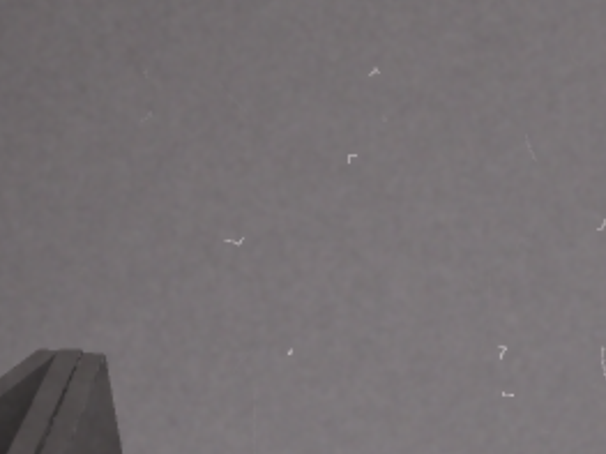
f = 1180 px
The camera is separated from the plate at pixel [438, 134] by 140 millimetres.
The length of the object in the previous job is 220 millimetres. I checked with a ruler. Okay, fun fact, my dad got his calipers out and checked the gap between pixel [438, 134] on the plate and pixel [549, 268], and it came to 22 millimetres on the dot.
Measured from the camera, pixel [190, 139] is 143 millimetres away.
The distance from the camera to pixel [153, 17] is 139 millimetres.
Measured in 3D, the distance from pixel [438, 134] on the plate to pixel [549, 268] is 22 millimetres.
